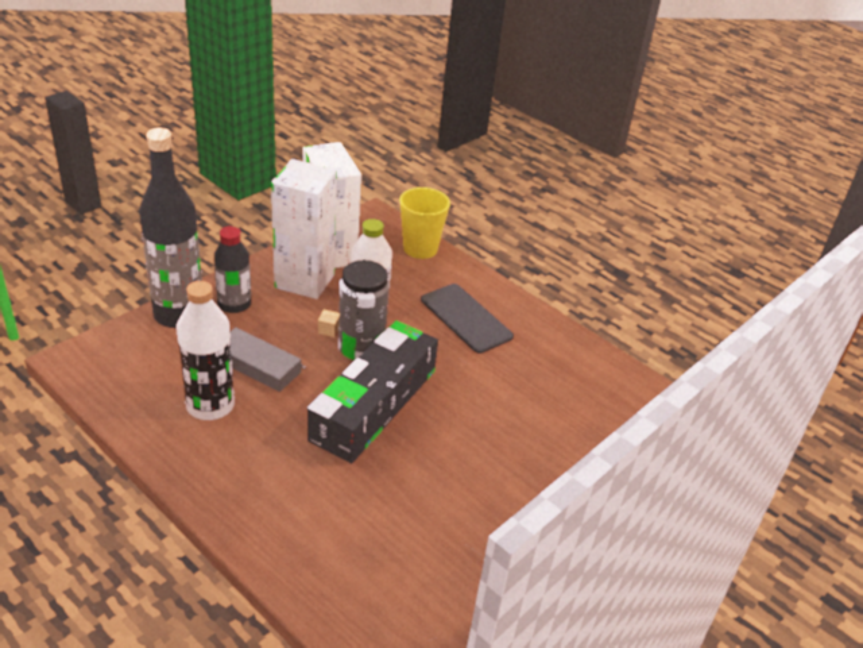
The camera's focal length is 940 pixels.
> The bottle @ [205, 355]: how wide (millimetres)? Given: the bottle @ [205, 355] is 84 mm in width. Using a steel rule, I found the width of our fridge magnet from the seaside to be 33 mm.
84 millimeters
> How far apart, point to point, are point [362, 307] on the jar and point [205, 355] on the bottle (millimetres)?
312 millimeters
